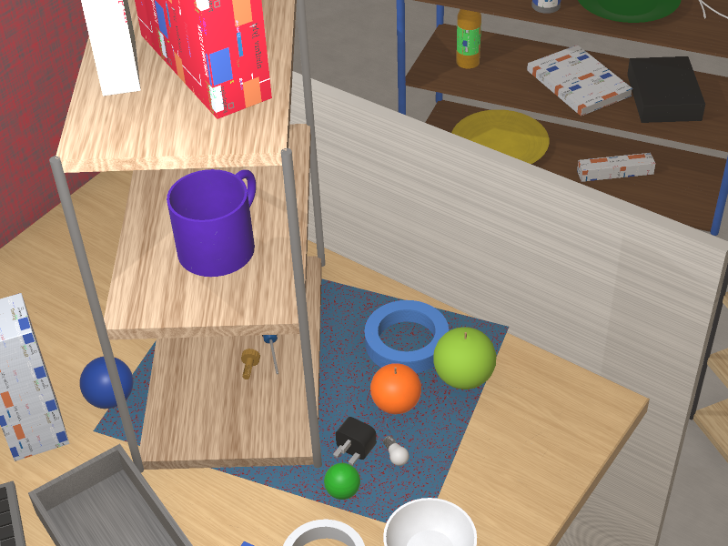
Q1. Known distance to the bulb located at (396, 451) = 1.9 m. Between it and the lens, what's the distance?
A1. 1.9 m

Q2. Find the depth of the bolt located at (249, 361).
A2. 2.03 m

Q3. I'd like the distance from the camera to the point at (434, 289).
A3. 2.52 m

